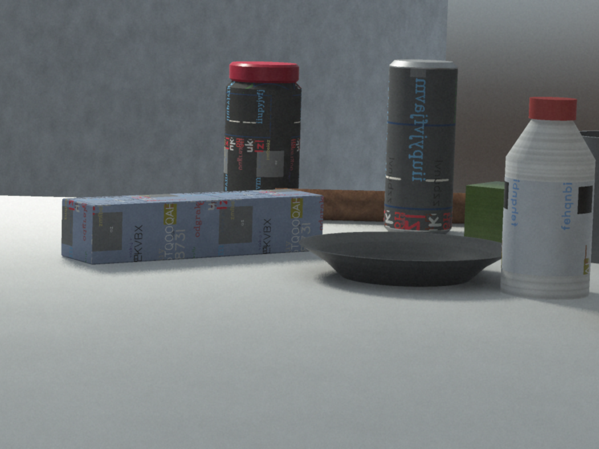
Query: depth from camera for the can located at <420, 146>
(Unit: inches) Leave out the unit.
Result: 62.1
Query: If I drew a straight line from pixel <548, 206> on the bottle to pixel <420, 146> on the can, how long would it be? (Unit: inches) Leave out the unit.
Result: 11.7
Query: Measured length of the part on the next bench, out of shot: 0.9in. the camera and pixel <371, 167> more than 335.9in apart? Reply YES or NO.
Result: NO
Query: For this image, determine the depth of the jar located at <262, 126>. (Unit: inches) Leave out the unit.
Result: 66.3
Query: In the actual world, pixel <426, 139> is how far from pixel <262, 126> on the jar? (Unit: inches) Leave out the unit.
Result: 6.6
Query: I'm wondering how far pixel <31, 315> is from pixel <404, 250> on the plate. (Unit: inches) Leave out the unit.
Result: 13.2
